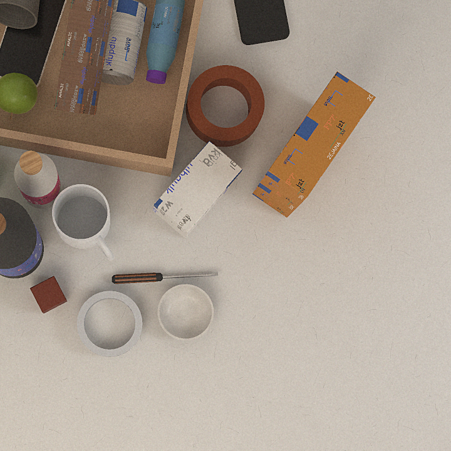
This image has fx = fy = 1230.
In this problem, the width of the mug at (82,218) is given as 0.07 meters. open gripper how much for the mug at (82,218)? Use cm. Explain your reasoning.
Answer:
Physical size = 7.0 cm (given)
No estimate is needed, so the answer is 7.0 cm.
